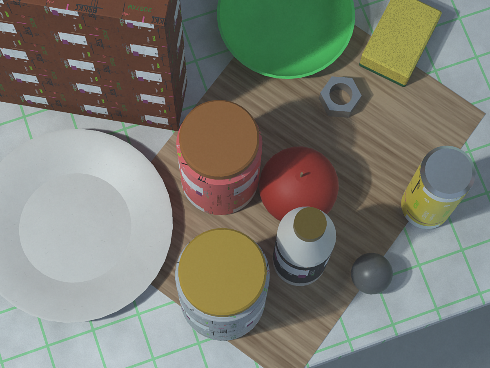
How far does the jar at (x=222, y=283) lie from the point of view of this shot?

About 106 centimeters.

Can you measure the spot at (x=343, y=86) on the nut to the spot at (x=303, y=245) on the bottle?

About 25 centimeters.

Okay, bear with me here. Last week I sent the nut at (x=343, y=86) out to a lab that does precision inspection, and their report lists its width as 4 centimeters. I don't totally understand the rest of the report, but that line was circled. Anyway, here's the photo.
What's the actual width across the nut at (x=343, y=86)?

4 centimeters.

